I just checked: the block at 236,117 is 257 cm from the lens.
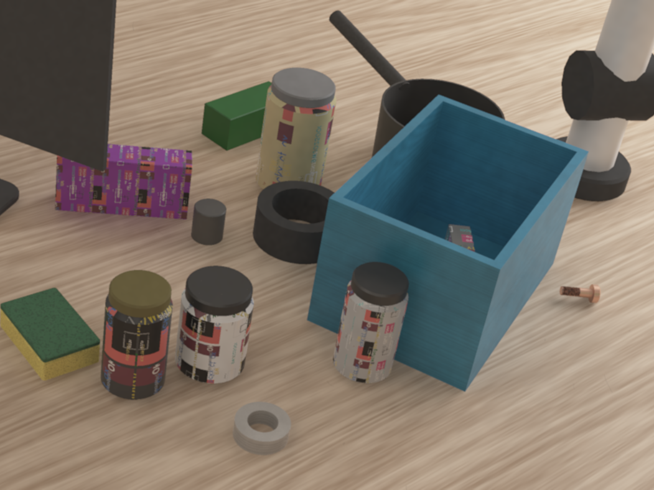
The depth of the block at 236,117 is 257 cm.
